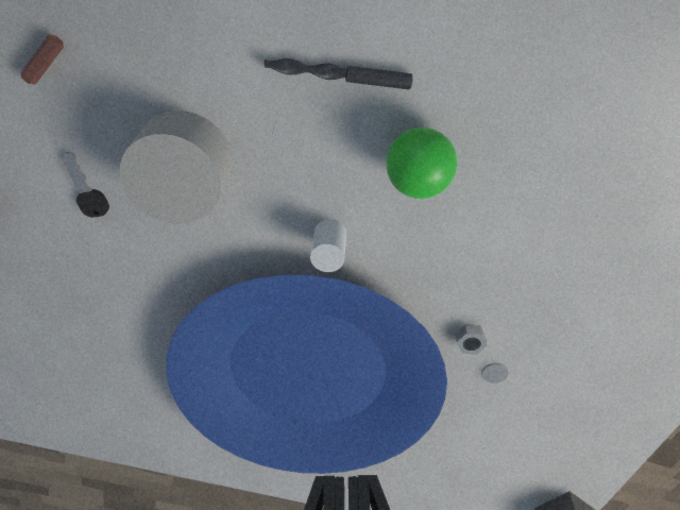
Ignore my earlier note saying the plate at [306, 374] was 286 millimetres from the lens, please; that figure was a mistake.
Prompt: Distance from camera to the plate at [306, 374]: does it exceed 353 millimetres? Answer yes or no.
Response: Yes.

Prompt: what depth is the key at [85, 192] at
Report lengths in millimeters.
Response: Roughly 390 millimetres.

